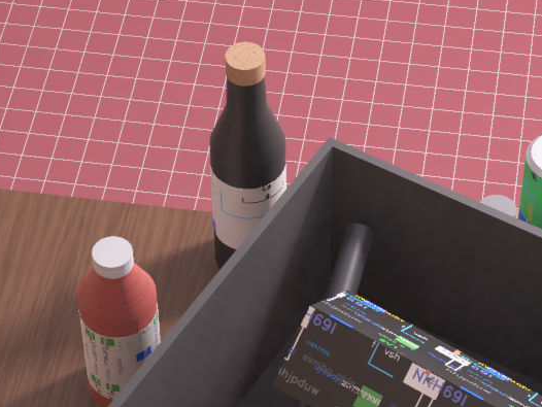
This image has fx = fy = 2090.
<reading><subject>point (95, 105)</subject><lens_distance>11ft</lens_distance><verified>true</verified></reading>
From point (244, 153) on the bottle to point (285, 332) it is 0.6ft.
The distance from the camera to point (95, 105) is 11ft.
